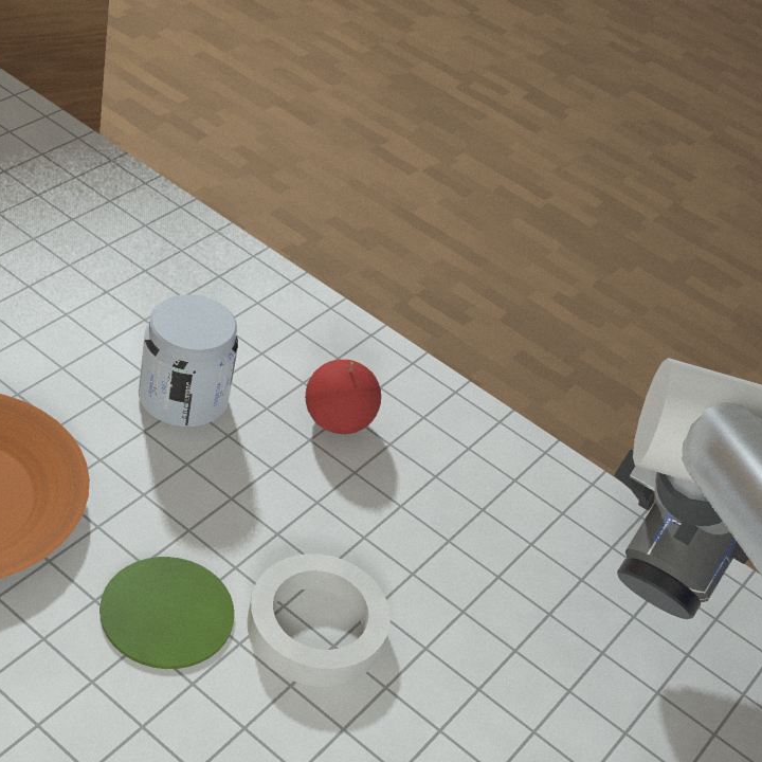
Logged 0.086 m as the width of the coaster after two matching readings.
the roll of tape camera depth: 0.841 m
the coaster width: 0.086 m
